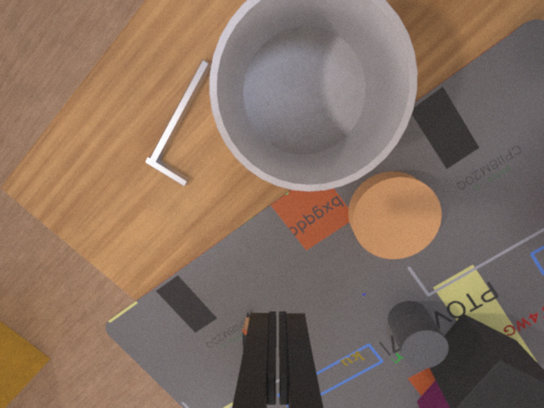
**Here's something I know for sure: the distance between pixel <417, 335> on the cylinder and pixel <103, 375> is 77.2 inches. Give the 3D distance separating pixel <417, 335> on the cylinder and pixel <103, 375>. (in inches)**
77.2 inches

